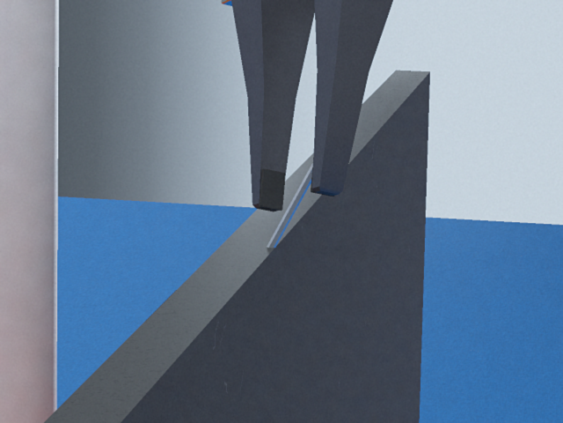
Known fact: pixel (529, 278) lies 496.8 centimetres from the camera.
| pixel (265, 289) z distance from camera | 77.1 centimetres |
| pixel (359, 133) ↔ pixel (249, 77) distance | 22.9 centimetres |
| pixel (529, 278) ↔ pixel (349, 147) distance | 425.1 centimetres |
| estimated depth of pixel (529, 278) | 496.8 centimetres |
